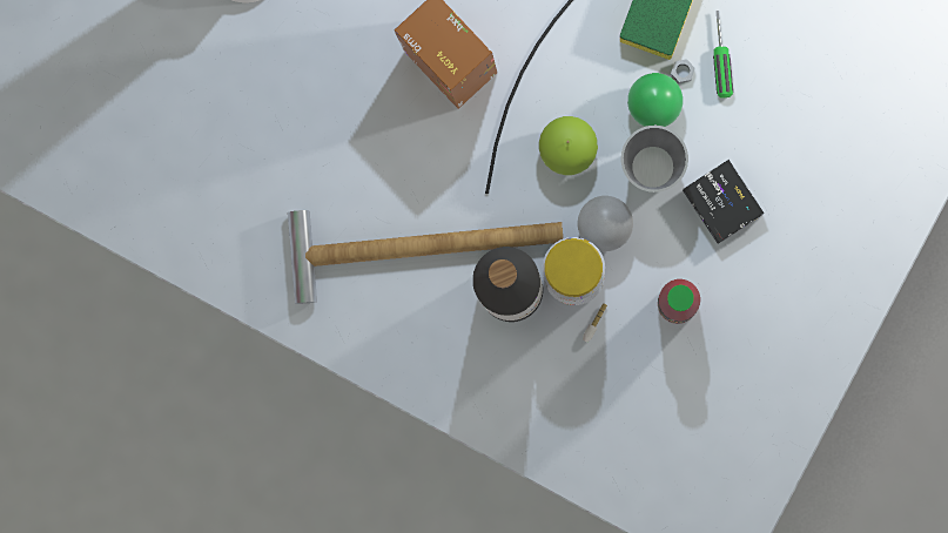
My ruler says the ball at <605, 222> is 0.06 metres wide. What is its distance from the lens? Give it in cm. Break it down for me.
Actual size ~ 6.0 cm (your figure)
Endpoints: (578, 223), (632, 223)
Size in the image = 632 - 578 = 54 px
Focal length ~ 2570 px
Depth = focal length * actual size / size in the image = 2570 * 6.0 / 54 = 285.6 cm
